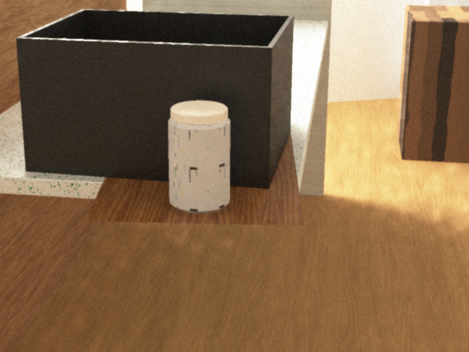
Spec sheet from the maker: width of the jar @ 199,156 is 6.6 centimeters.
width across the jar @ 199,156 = 6.6 centimeters
